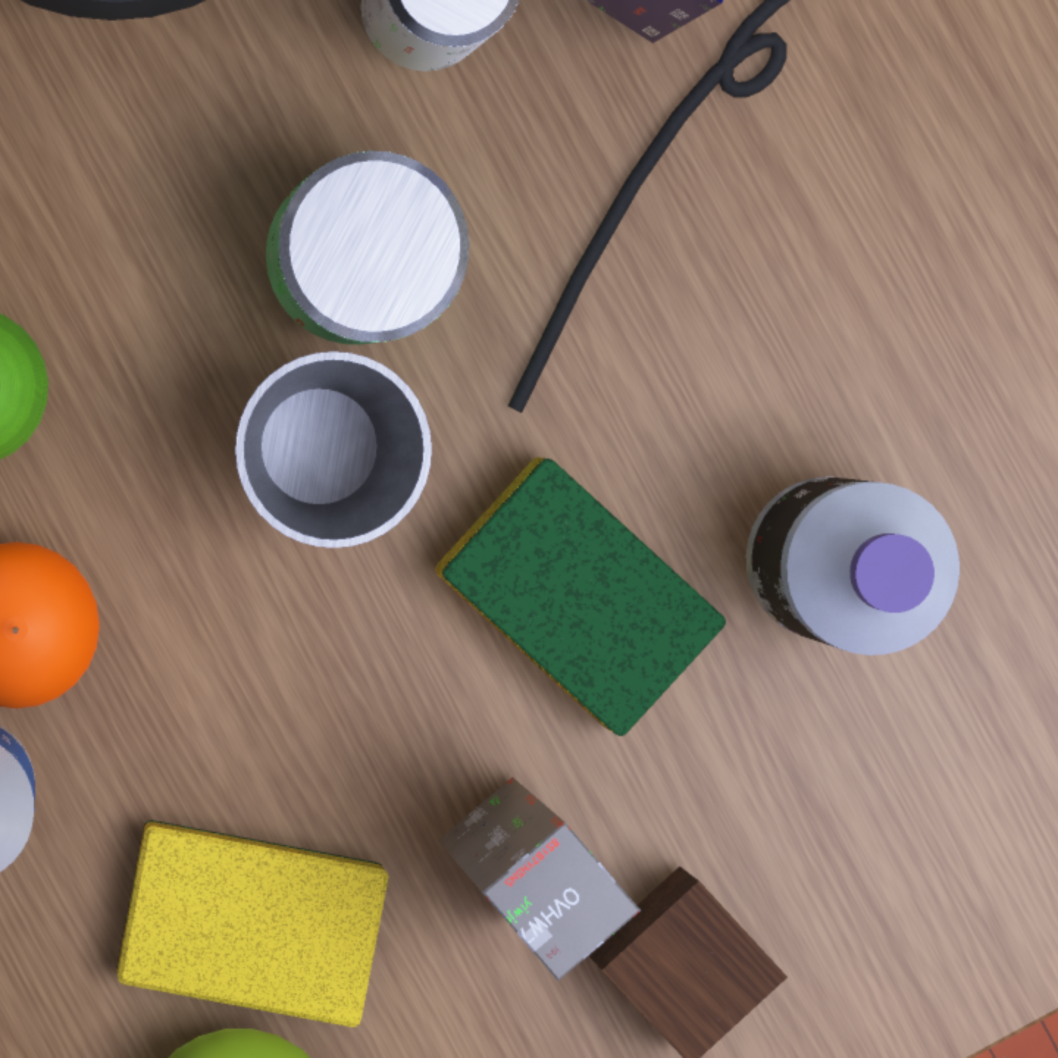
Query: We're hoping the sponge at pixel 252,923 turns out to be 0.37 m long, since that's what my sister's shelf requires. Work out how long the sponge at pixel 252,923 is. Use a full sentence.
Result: The overall length of the sponge at pixel 252,923 works out to 0.1 m.
